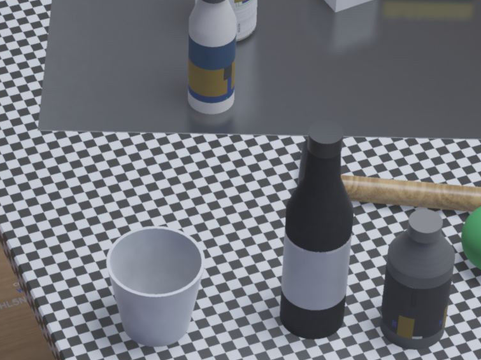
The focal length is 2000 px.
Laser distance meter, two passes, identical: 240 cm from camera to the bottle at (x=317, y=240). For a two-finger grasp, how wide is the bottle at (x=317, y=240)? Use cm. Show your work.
Depth = 240.0 cm (given)
Edge pixels: (284, 227), (352, 232)
Apparent size = sqrt((352 - 284)^2 + (232 - 227)^2) = 68 px
Real size = depth * apparent size / focal length = 240.0 * 68 / 2000 = 8.2 cm
